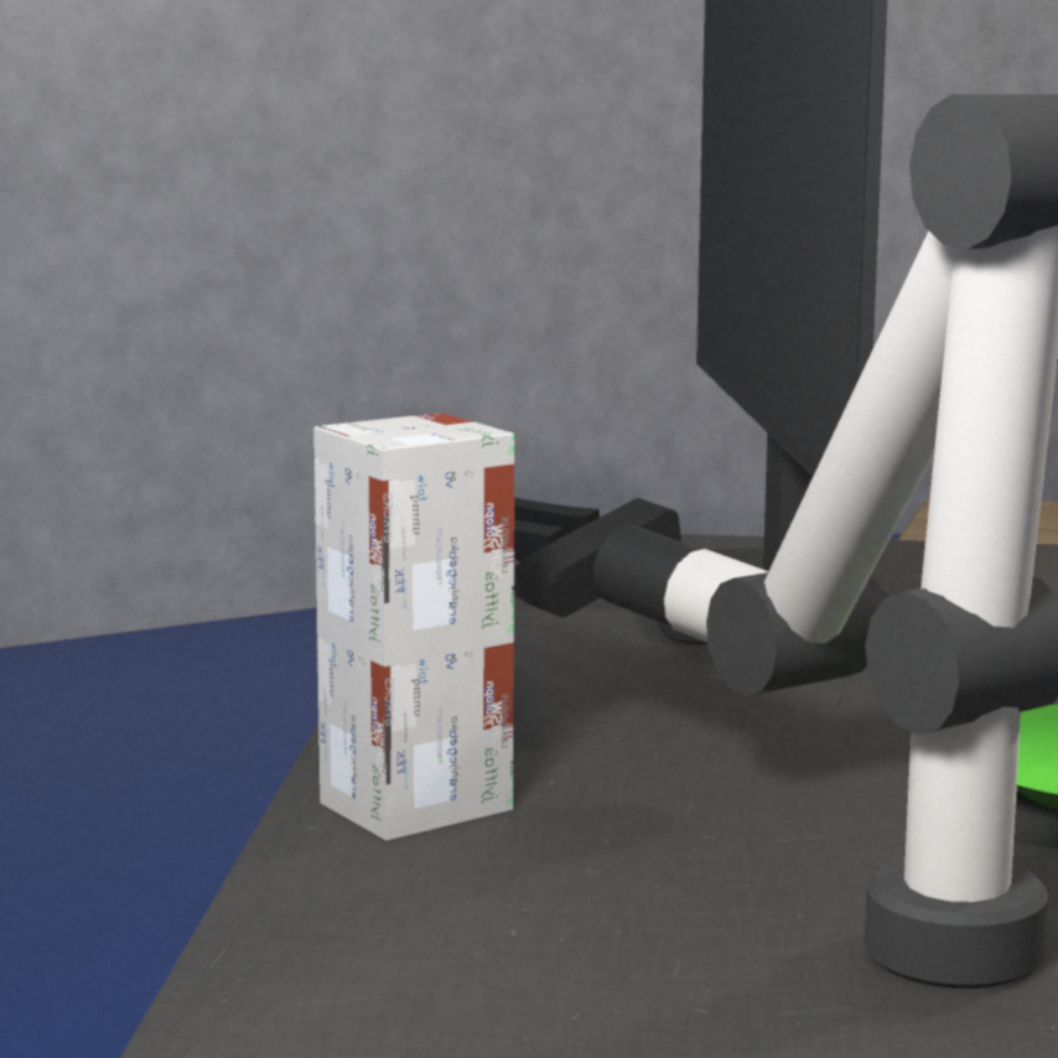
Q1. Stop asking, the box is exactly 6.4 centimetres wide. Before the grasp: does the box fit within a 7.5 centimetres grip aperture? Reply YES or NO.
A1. YES

